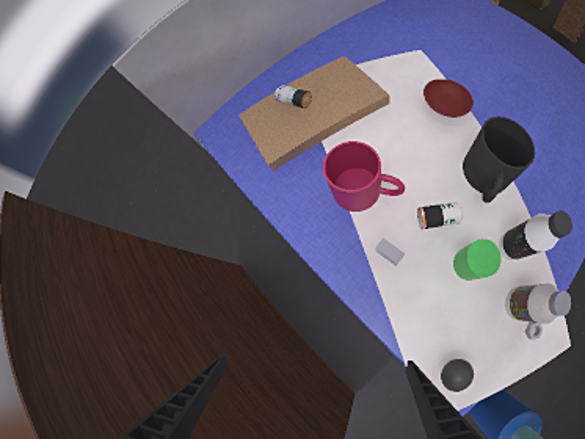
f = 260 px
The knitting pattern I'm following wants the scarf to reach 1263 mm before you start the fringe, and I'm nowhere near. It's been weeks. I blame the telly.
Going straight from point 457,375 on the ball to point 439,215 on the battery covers 224 mm.
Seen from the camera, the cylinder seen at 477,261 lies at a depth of 268 mm.
